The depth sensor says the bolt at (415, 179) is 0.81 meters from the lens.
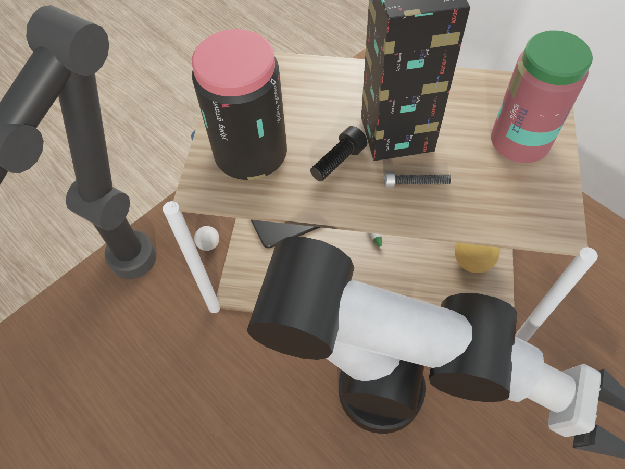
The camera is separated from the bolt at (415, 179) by 0.81 meters.
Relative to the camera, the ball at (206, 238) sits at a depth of 1.15 meters.
